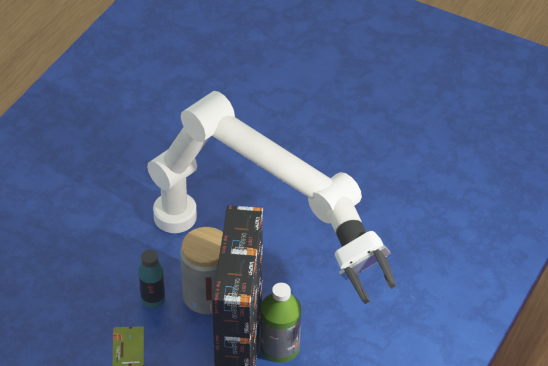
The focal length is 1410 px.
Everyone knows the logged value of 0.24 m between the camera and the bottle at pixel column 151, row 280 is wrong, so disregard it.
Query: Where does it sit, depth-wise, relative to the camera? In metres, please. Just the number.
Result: 2.46
